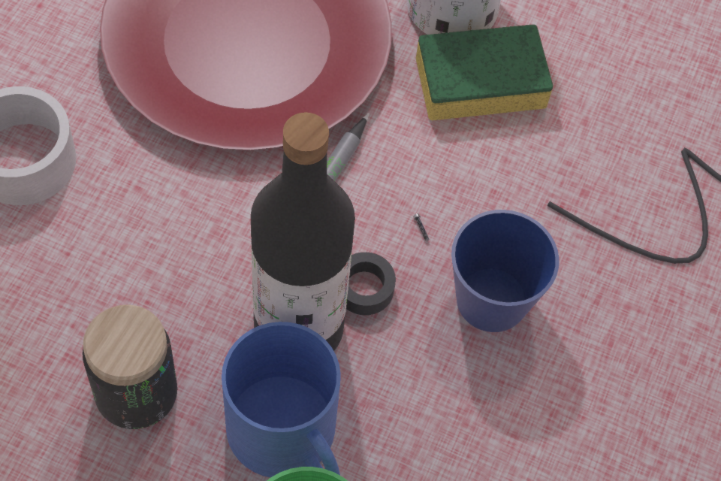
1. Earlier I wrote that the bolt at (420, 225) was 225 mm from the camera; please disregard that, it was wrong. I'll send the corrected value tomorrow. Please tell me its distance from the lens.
1224 mm.
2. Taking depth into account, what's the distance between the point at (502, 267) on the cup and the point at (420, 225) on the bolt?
80 mm.
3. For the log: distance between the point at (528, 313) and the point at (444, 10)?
292 mm.
